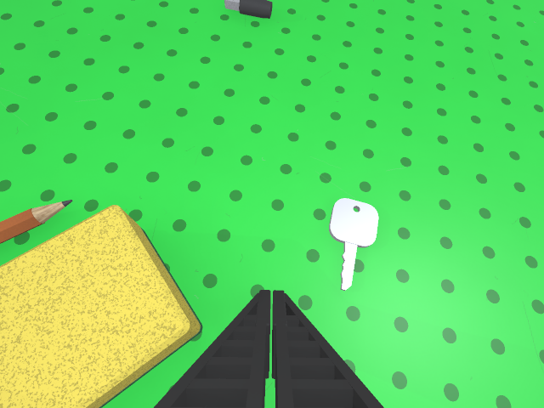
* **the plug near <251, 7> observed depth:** 23 centimeters
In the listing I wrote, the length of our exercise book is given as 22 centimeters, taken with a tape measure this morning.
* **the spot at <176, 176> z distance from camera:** 17 centimeters
